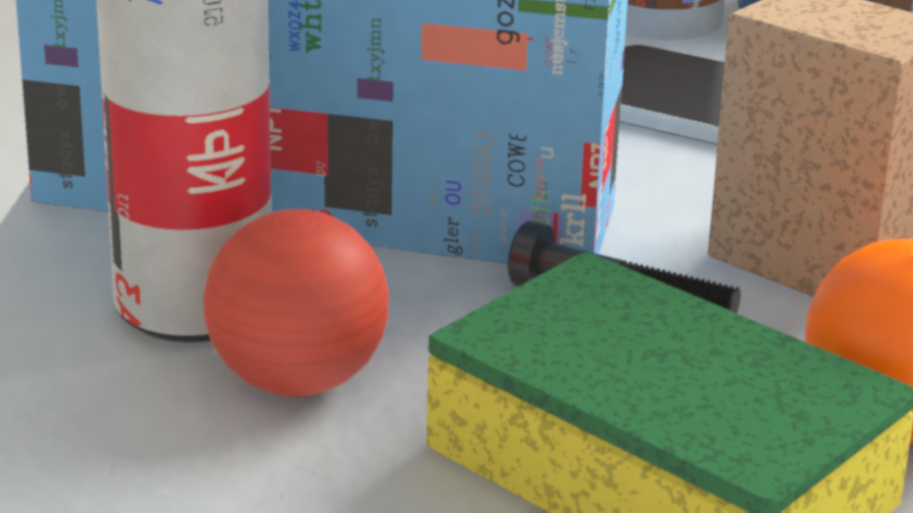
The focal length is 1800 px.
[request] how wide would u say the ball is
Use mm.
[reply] 55 mm
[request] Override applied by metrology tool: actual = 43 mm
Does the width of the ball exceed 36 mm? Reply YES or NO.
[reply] YES
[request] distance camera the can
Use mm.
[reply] 428 mm
